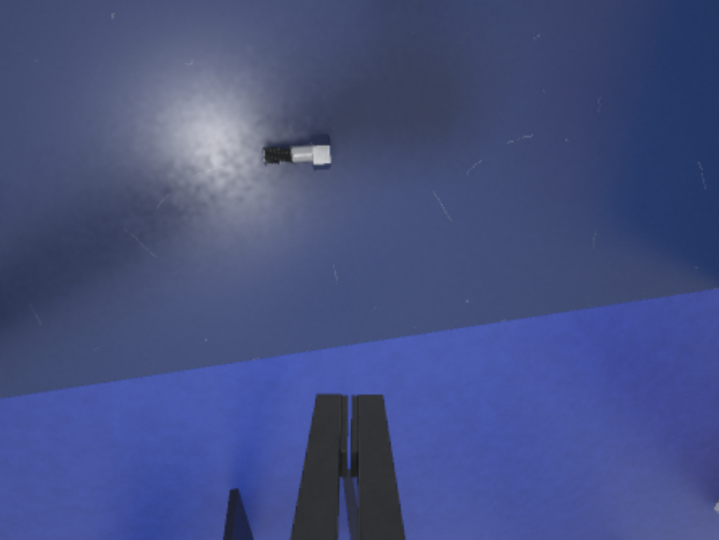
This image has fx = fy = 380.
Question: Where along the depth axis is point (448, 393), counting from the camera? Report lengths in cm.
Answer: 150.2 cm

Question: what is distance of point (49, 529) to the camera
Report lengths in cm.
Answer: 143.9 cm

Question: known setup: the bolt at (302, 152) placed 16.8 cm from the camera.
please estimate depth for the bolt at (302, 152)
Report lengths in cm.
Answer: 16.8 cm

